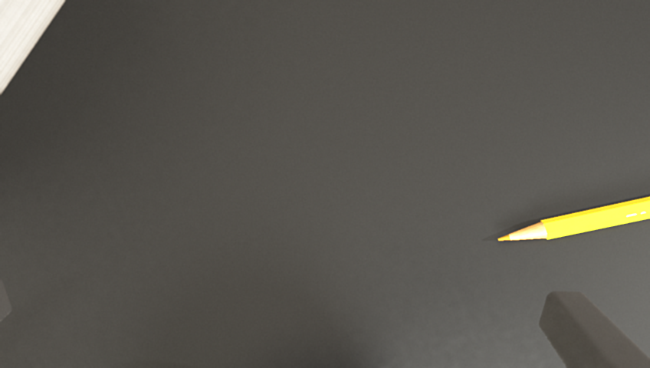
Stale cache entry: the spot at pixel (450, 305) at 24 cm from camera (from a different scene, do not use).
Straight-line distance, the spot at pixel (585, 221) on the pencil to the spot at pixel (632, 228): 2.6 cm.
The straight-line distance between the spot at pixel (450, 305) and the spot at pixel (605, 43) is 17.9 cm.
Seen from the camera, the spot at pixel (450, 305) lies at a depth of 23.2 cm.
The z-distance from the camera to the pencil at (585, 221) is 21.4 cm.
